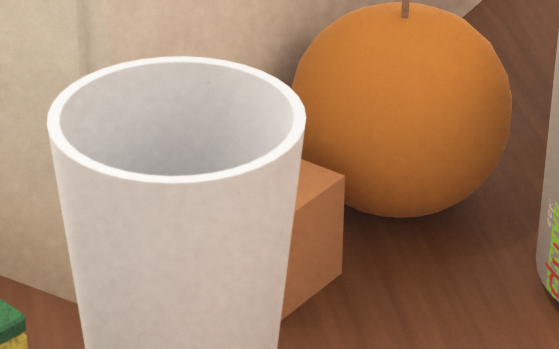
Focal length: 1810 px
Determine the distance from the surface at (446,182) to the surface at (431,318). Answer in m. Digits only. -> 0.049
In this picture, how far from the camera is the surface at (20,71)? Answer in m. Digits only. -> 0.551
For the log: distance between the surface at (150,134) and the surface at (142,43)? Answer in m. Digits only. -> 0.055
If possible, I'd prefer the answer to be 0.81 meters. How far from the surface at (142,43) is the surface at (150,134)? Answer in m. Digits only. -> 0.055
